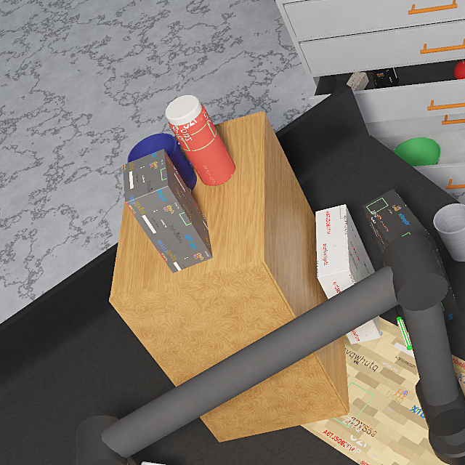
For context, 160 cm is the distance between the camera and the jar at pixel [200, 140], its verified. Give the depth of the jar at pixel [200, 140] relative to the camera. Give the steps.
Distance from the camera: about 160.0 cm (given)
There's nothing to calculate: the depth is 160.0 cm.
